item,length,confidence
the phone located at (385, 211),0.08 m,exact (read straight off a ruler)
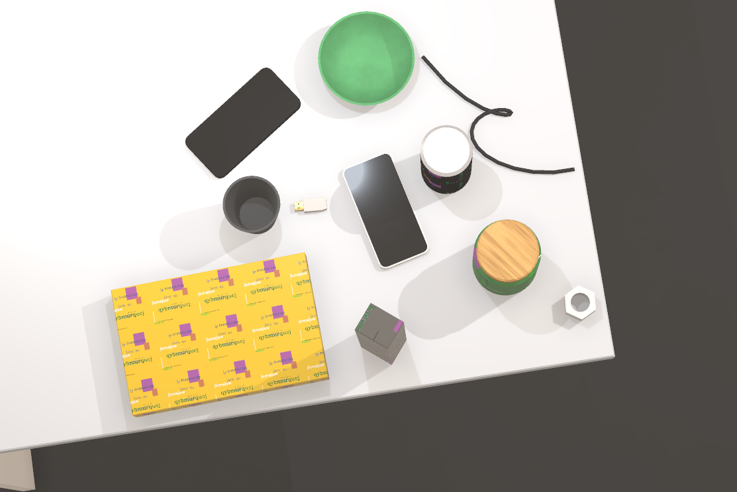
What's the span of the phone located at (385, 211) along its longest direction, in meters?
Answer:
0.08 m.
